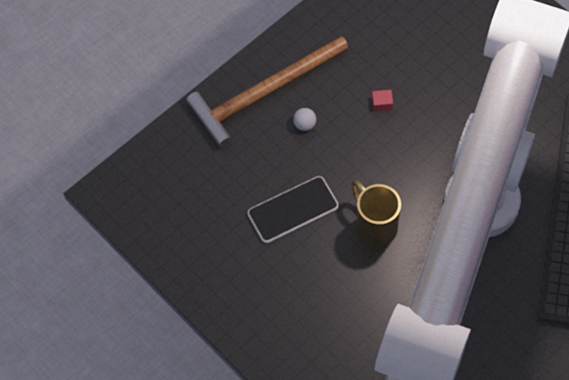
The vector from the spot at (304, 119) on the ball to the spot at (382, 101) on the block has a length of 14 cm.
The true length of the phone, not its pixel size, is 14 cm.
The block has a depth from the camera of 237 cm.
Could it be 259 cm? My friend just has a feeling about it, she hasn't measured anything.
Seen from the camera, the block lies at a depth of 237 cm.
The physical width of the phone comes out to 7 cm.
